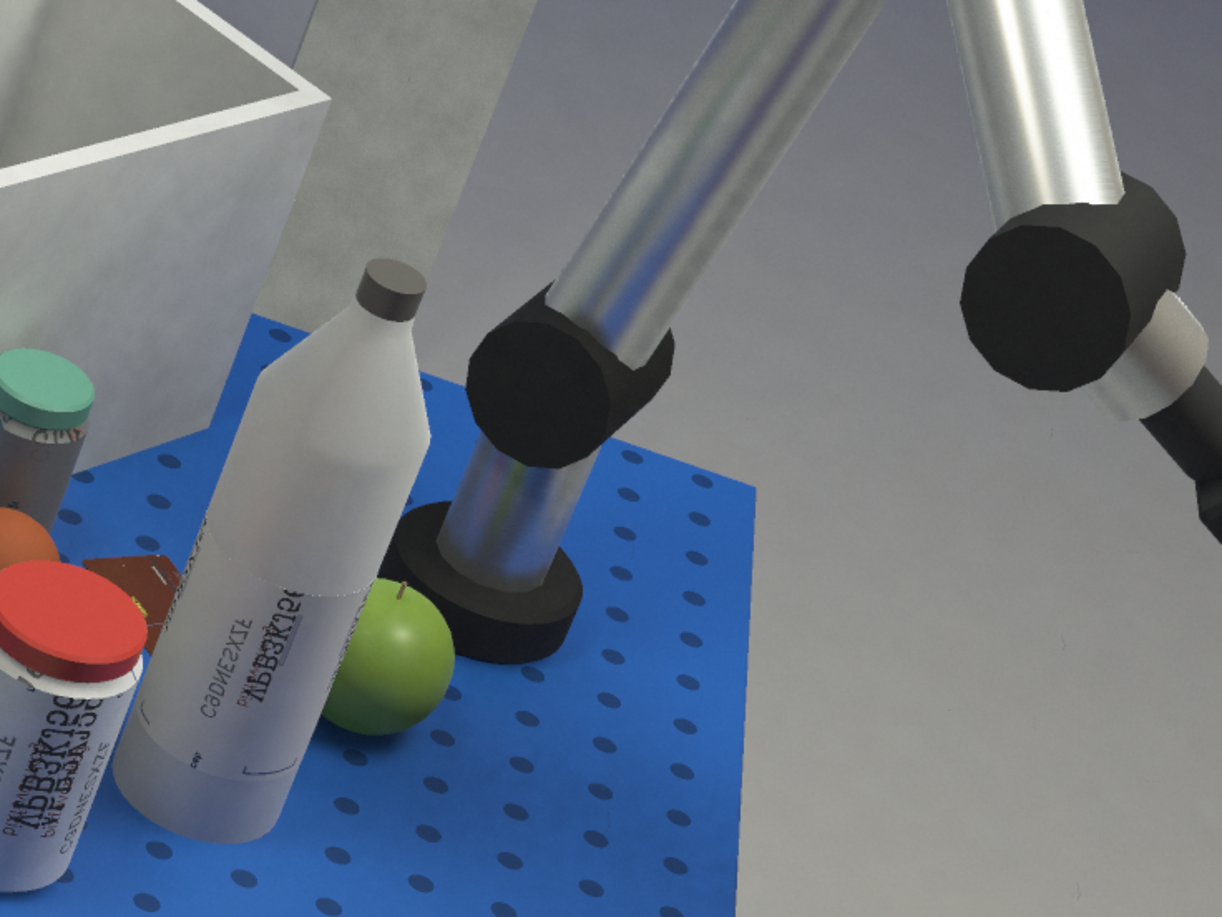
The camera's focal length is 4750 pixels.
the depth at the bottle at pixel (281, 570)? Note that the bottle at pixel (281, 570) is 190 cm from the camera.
It's 190 cm, as stated.

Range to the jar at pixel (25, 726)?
185 cm.

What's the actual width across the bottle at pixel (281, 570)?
7 cm wide.

